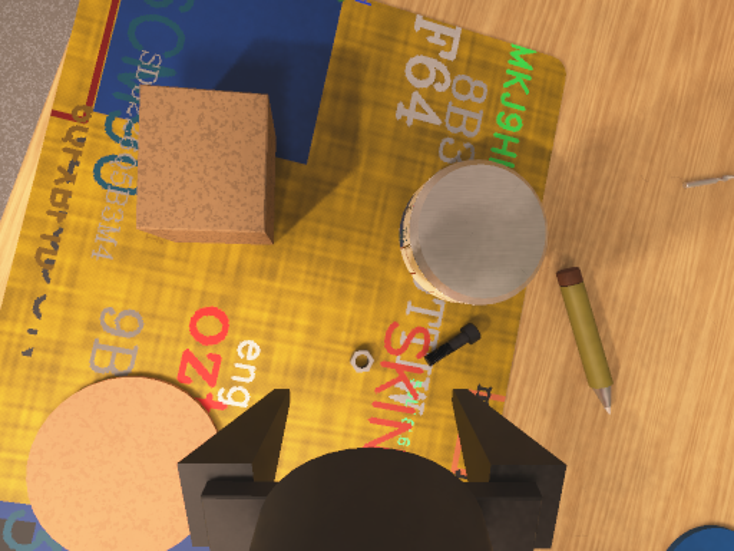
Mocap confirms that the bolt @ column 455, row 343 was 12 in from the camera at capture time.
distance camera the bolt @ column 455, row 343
12 in, as you mentioned.
